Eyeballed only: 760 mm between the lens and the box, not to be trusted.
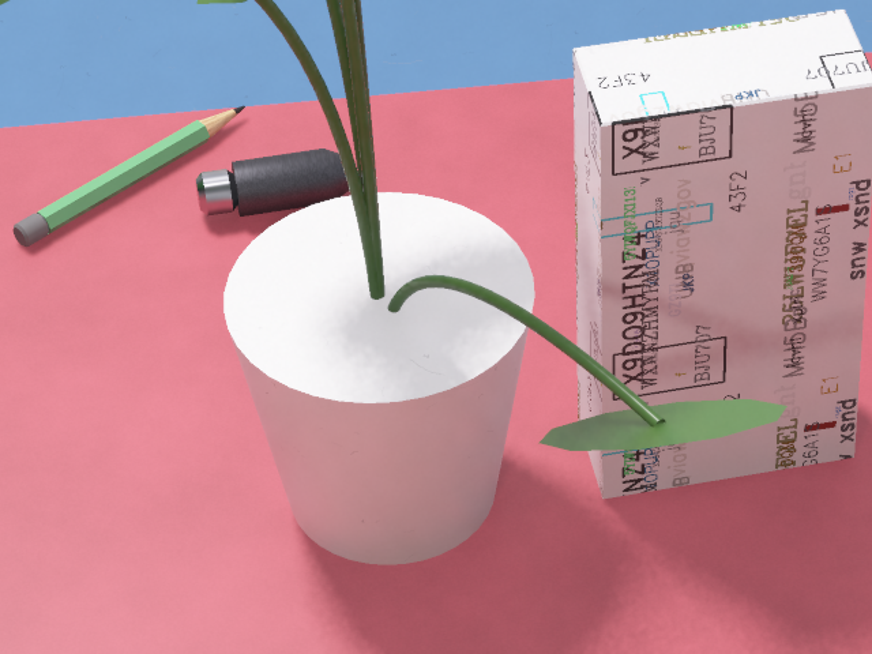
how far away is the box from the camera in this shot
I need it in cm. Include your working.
Actual size ≈ 9.3 cm
Edges: (577, 256), (867, 252)
Apparent size = √((867 - 577)² + (256 - 252)²) = 290 px
Focal length ≈ 3380 px
Depth = focal length · actual size / apparent size = 3380 · 9.3 / 290 = 108.4 cm
